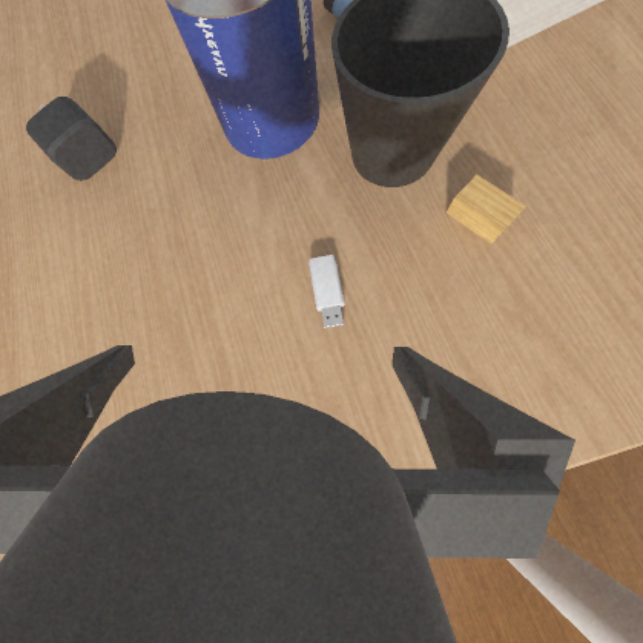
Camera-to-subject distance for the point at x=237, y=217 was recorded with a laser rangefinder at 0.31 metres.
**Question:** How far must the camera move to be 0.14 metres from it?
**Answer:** That comes to 0.17 metres.

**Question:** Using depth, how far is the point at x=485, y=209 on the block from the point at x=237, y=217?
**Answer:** Straight line: 0.205 metres.

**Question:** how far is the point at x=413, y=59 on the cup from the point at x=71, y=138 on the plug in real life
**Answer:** 0.301 metres

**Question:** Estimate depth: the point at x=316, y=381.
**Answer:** It's 0.278 metres away.

